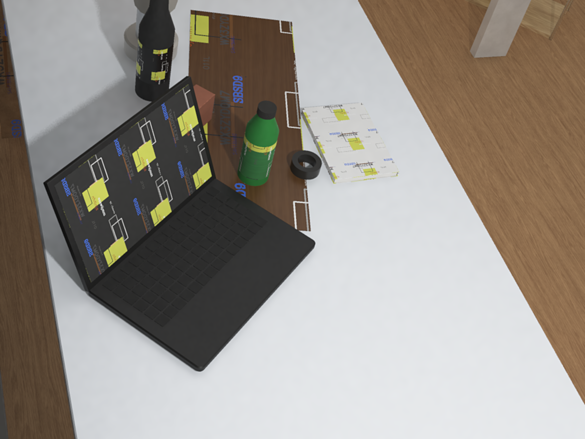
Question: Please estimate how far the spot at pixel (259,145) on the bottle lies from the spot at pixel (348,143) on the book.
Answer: 0.23 m or so.

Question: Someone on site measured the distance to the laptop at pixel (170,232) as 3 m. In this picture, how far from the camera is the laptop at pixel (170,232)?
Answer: 3 m, as you mentioned.

